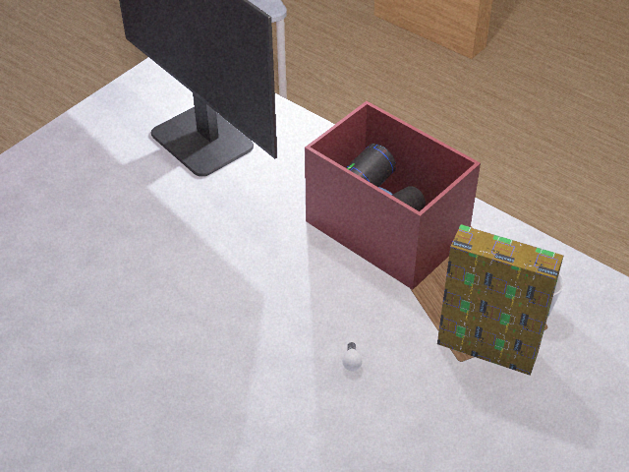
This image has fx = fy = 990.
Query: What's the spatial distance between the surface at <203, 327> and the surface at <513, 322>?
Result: The straight-line distance between the surface at <203, 327> and the surface at <513, 322> is 0.62 meters.
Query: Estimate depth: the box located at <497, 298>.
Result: The camera sees the box located at <497, 298> at a depth of 1.79 meters.
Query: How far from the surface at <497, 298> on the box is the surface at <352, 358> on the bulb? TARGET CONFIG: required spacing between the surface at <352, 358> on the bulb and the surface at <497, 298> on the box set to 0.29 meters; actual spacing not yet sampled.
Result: As the crow flies, the surface at <352, 358> on the bulb to the surface at <497, 298> on the box is 0.3 meters.
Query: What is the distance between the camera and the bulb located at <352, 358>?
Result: The distance between the lens and the bulb located at <352, 358> is 1.89 meters.
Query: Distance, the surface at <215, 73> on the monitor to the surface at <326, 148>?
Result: The vector from the surface at <215, 73> on the monitor to the surface at <326, 148> has a length of 0.3 meters.
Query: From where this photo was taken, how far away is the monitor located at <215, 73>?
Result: The distance from the camera to the monitor located at <215, 73> is 2.15 meters.
